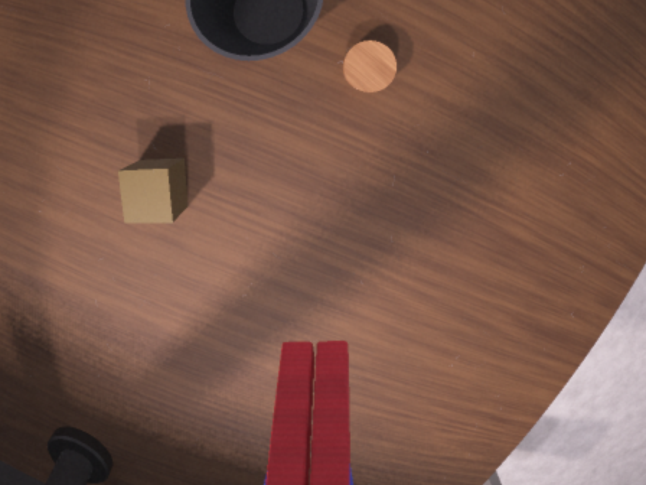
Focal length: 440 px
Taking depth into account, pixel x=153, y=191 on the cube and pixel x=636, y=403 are 208.3 centimeters apart.
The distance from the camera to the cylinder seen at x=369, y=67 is 29.8 centimeters.
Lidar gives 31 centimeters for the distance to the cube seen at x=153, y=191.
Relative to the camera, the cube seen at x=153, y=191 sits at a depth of 31 centimeters.
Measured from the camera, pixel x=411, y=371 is 41.8 centimeters away.
